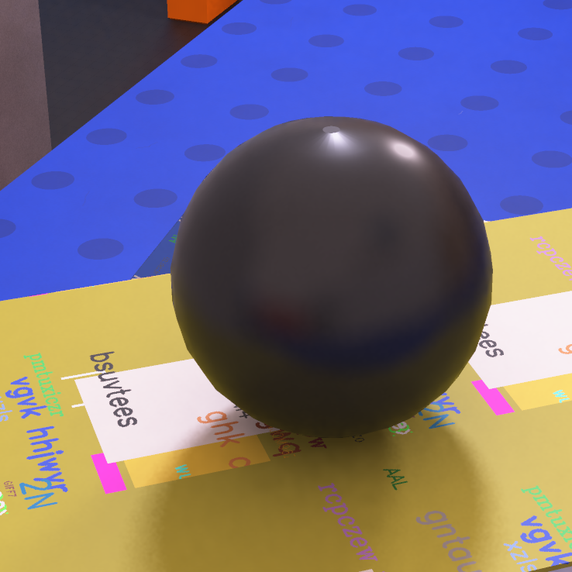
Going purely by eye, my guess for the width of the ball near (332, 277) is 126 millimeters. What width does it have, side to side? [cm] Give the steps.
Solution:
Depth ≈ 30.4 cm
Endpoints: (170, 277), (492, 277)
Apparent size = 492 - 170 = 322 px
Focal length ≈ 1770 px
Actual size = depth · apparent size / focal length = 30.4 · 322 / 1770 = 5.5 cm
